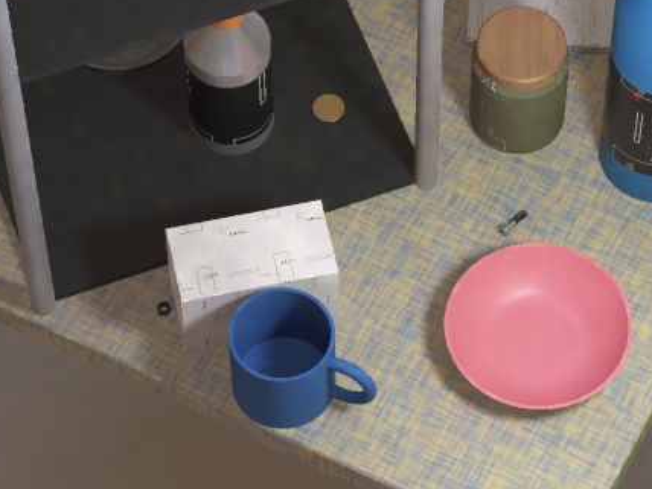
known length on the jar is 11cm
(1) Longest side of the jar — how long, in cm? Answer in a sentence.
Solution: The true length of the jar, not its pixel size, is 11cm.
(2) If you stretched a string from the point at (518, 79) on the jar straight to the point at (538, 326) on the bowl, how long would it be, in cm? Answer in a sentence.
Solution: Taking depth into account, the point at (518, 79) on the jar and the point at (538, 326) on the bowl are 17cm apart.
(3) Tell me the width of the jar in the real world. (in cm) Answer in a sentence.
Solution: The true width of the jar is 7cm.
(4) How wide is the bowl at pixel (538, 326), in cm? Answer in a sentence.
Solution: Edge to edge, the bowl at pixel (538, 326) spans 13cm.
